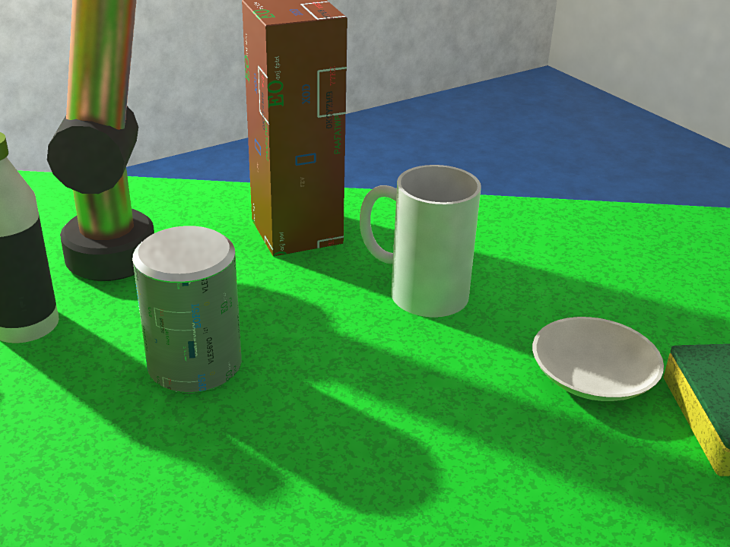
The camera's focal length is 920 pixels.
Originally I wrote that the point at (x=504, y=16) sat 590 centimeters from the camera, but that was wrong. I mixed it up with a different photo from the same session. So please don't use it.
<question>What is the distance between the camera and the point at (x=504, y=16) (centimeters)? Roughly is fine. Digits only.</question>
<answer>370</answer>
